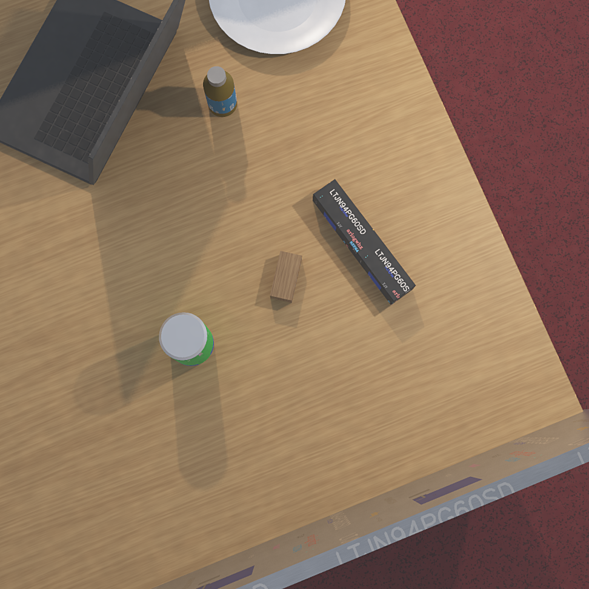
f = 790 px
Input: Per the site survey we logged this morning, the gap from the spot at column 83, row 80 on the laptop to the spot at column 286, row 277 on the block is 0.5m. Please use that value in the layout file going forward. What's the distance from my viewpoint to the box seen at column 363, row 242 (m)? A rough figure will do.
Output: The depth is 1.3m.
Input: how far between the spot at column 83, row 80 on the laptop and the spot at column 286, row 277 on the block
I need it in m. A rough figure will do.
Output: I get 0.5m.
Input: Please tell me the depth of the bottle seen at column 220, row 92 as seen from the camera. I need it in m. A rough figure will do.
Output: The camera is 1.3m from the bottle seen at column 220, row 92.
